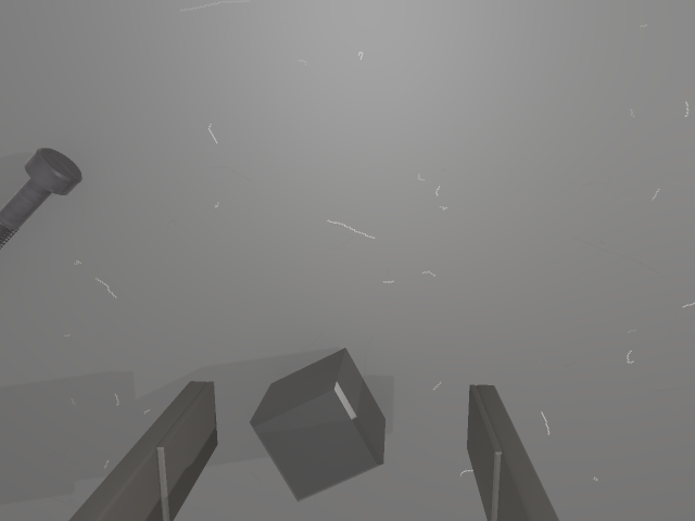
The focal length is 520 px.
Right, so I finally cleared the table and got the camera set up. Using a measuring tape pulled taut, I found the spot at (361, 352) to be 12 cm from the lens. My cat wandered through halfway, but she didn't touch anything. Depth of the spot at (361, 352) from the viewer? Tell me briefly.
It's 12 cm away.

